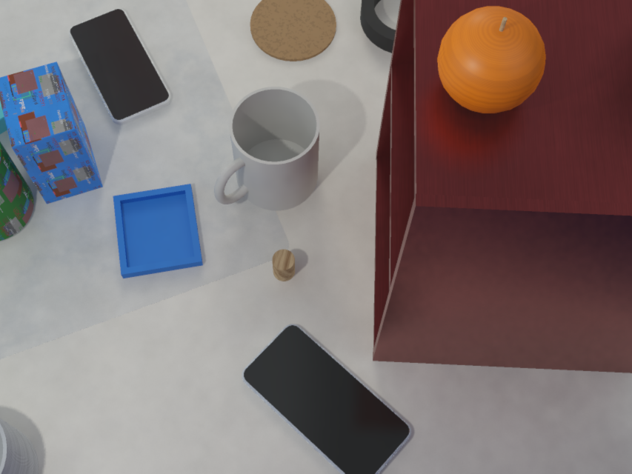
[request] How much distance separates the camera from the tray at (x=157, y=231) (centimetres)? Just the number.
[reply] 88.5
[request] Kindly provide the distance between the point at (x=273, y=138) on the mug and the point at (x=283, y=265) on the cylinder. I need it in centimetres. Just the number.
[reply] 16.2
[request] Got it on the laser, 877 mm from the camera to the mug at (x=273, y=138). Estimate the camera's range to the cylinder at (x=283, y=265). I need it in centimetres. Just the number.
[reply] 79.5
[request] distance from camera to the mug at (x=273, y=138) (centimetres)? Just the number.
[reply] 87.7
